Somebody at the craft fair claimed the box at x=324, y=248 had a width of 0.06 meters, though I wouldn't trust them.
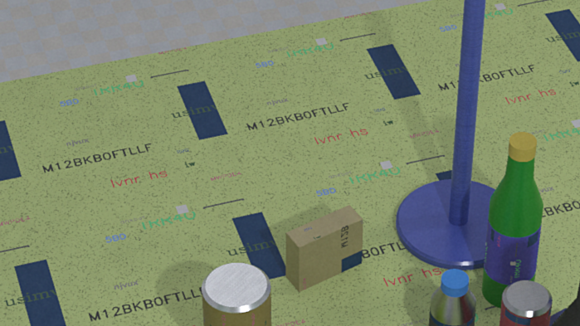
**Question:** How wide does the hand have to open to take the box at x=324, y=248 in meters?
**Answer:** 0.1

